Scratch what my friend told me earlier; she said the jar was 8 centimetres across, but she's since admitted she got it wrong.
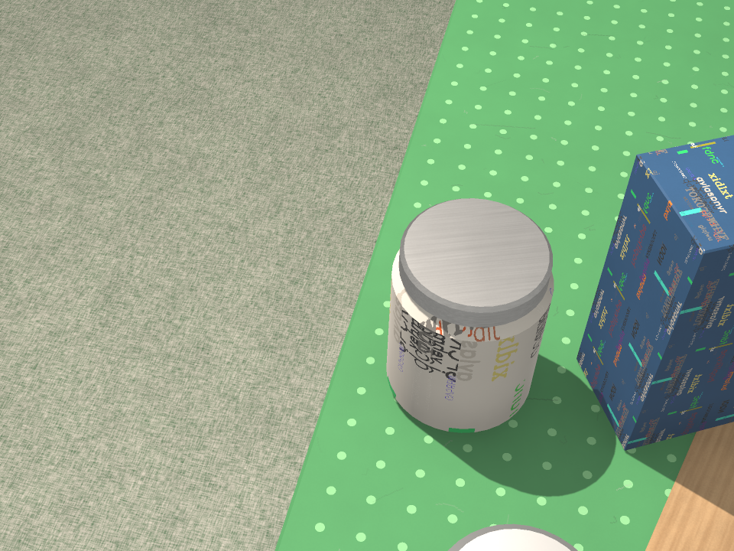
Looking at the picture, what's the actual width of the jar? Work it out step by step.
Distance ≈ 50.6 cm
Endpoints: (390, 310), (546, 320)
Size in pixels = √((546 - 390)² + (320 - 310)²) = 156 px
Focal length ≈ 1020 px
Real size = distance × size in pixels / focal length = 50.6 × 156 / 1020 = 7.7 cm
